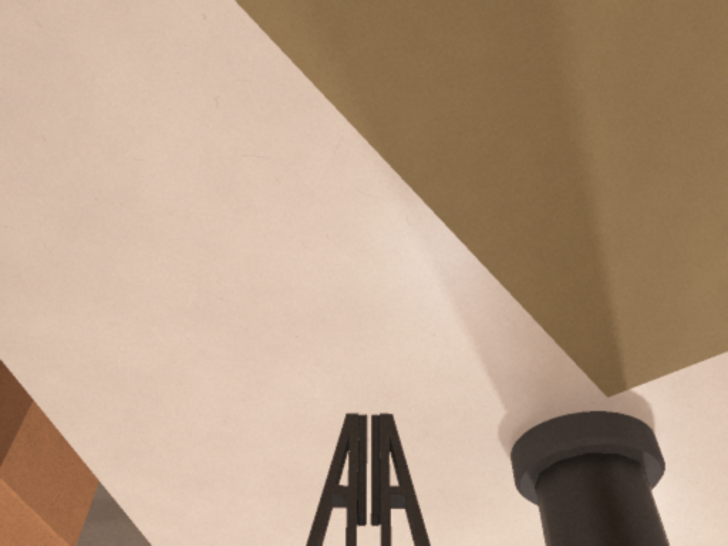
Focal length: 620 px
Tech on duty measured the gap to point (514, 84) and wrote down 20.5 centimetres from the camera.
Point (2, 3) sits 19.1 centimetres from the camera.
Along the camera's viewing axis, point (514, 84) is 20.5 centimetres out.
